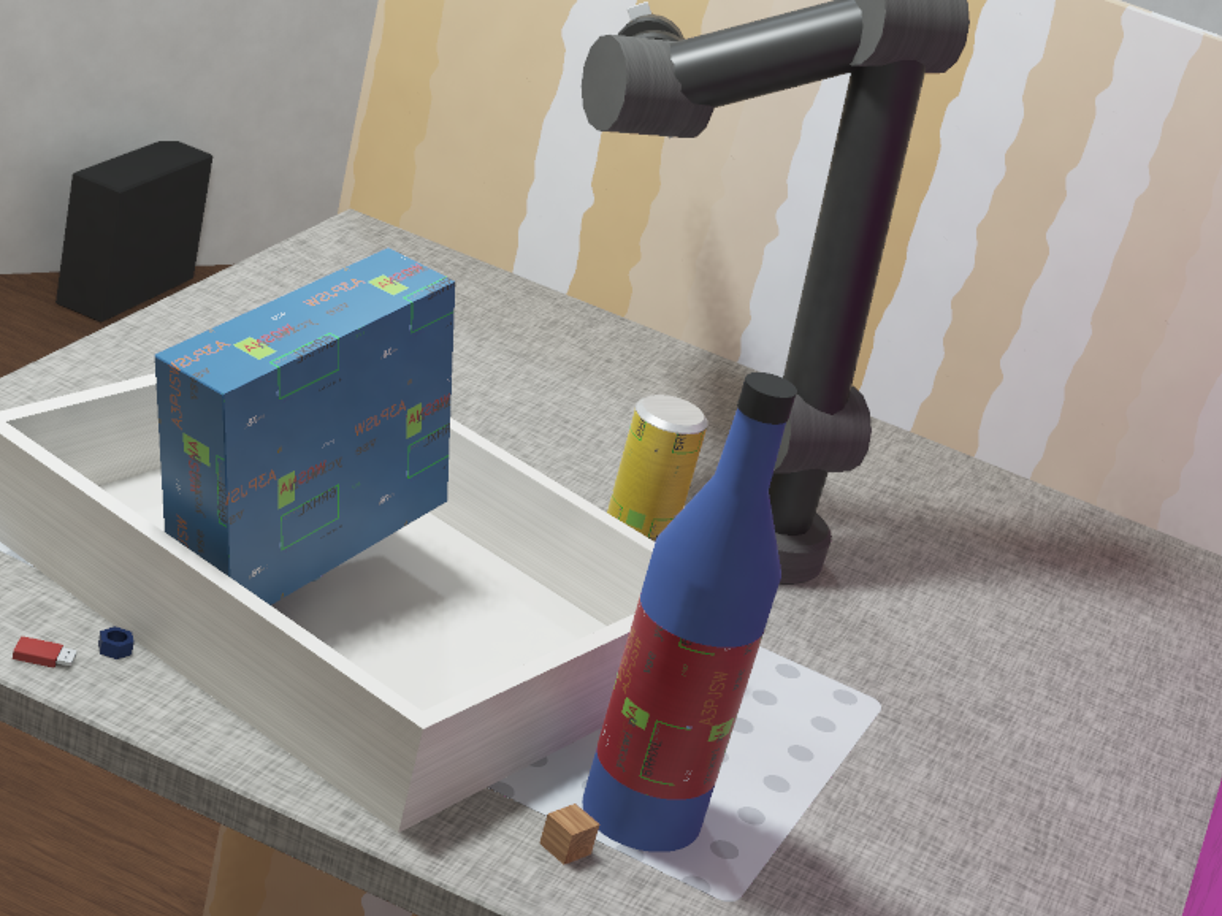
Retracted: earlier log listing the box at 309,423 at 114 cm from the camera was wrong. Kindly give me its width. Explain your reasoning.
Distance ≈ 138.6 cm
Edges: (164, 501), (451, 370)
Apparent span = √((451 − 164)² + (501 − 370)²) = 315 px
Focal length ≈ 2160 px
Real span = distance × apparent span / focal length = 138.6 × 315 / 2160 = 20.2 cm
